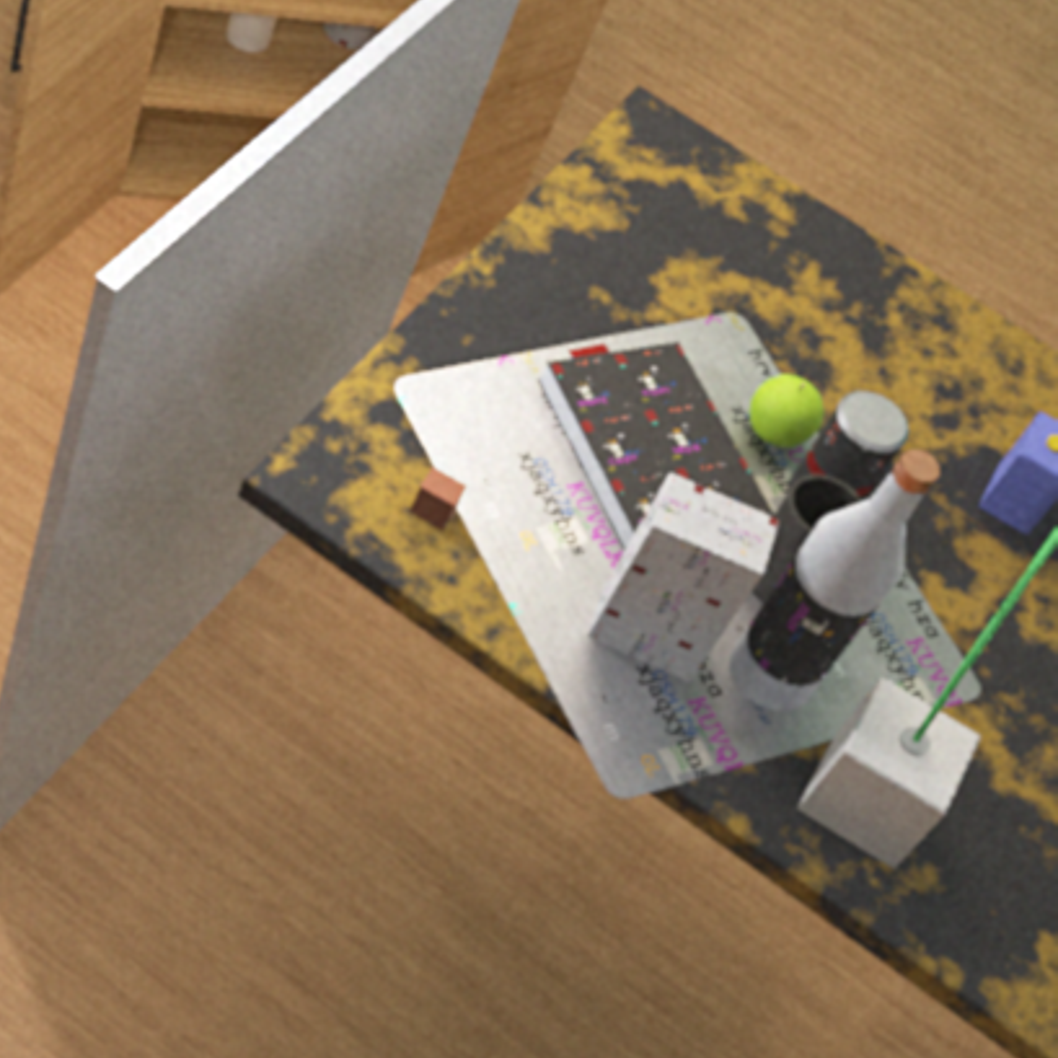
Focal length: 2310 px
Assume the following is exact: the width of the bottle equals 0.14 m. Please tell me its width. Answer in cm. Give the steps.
True size = 14.0 cm (as stated)
There's nothing to calculate: the width is 14.0 cm.
